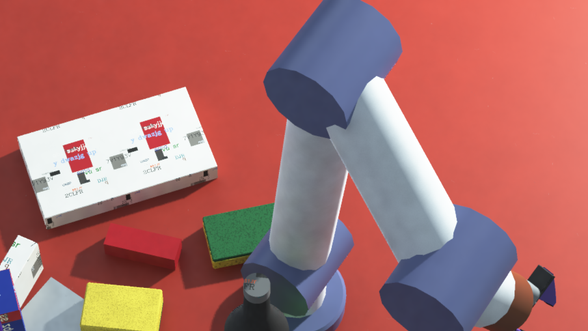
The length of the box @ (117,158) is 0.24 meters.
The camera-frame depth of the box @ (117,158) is 2.27 meters.
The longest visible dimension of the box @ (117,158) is 0.24 meters.
